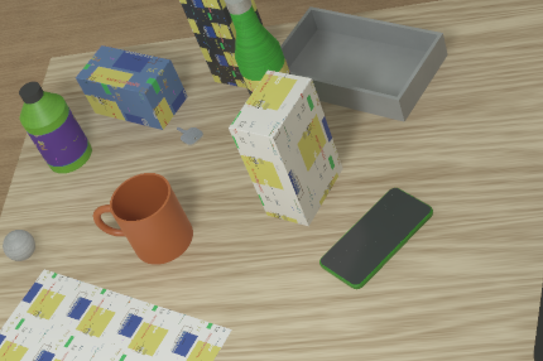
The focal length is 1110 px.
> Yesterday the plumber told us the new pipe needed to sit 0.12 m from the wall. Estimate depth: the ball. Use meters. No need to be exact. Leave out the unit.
1.4
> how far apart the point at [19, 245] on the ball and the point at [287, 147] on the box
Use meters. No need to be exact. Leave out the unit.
0.4
